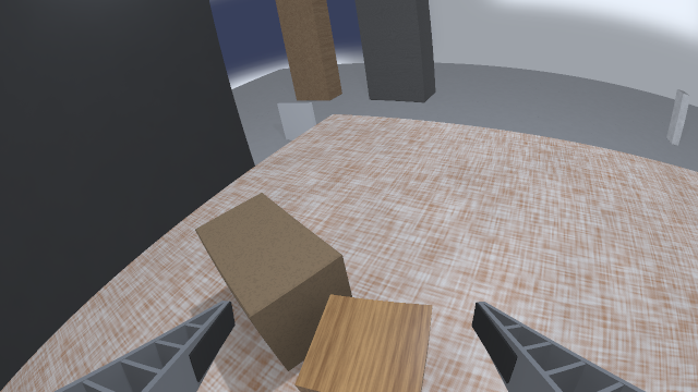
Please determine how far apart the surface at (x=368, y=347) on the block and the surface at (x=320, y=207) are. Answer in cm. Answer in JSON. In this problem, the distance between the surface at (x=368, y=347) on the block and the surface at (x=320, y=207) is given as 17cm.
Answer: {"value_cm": 17}
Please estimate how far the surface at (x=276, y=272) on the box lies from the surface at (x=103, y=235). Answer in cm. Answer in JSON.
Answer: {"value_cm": 47}
